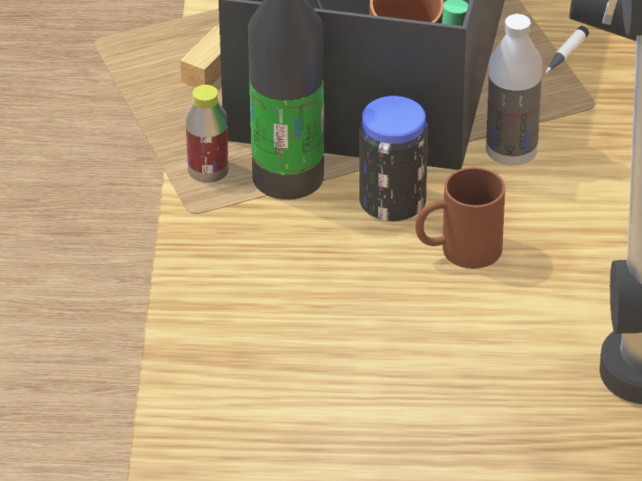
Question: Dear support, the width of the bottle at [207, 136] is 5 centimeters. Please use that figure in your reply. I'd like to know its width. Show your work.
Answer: Actual span = 5.0 cm, as given
No estimate is needed, so the answer is 5.0 cm.
